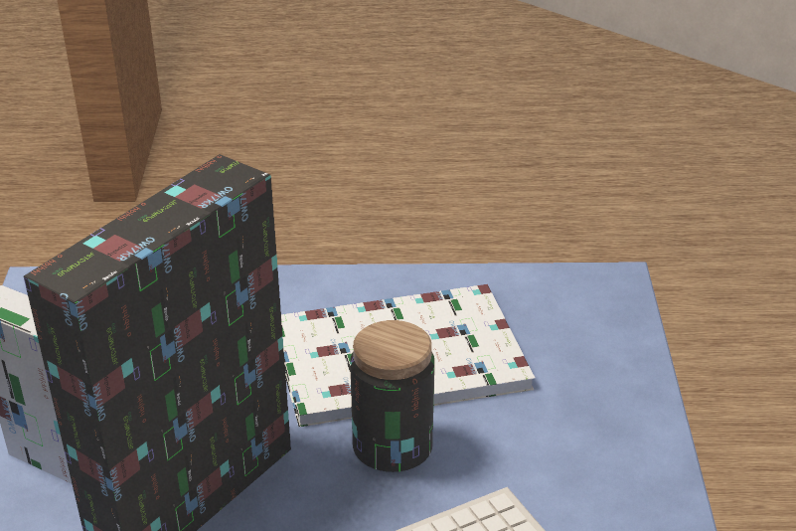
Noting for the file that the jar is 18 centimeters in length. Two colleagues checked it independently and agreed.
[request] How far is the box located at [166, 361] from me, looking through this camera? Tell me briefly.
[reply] Along the camera's viewing axis, the box located at [166, 361] is 128.2 centimeters out.
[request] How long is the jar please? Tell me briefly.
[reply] Along its longest axis, the jar measures 18 centimeters.
